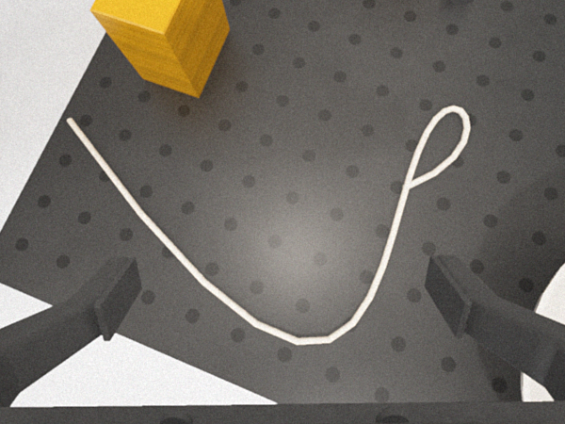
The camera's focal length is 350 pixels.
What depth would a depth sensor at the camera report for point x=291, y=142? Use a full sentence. The distance from the camera to point x=291, y=142 is 9 inches.
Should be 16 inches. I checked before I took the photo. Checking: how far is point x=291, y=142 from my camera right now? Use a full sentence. The camera is separated from point x=291, y=142 by 16 inches.
